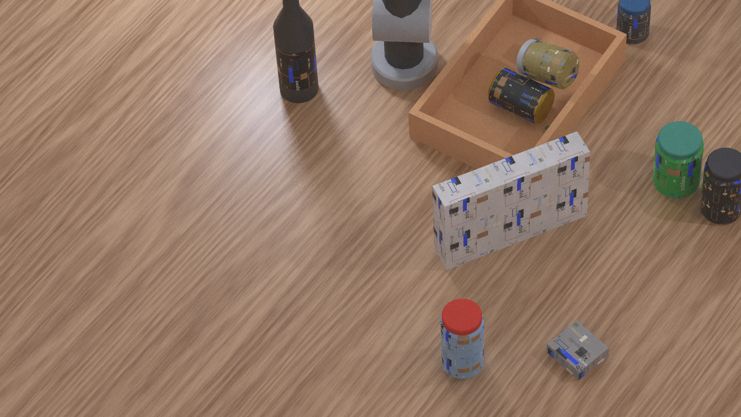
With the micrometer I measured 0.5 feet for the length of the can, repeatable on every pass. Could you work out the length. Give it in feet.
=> 0.5 feet.
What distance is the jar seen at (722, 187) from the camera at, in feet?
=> Roughly 18.7 feet.
